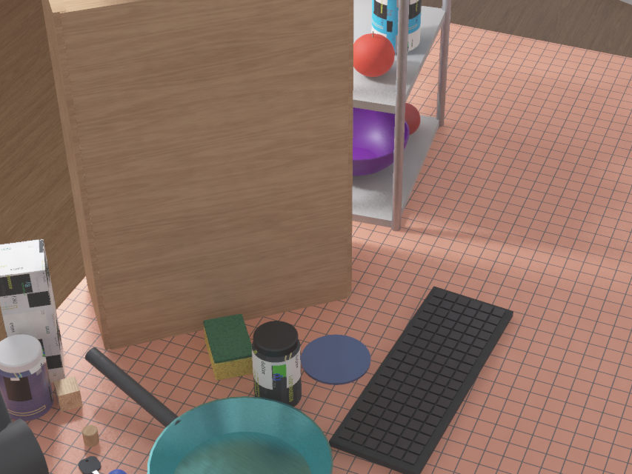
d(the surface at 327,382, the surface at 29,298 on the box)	0.43m
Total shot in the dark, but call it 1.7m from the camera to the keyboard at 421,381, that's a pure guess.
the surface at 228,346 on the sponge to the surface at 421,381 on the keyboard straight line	0.28m
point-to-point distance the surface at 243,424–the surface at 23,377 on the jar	0.3m
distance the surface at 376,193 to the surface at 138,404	0.62m
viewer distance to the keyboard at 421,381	1.81m
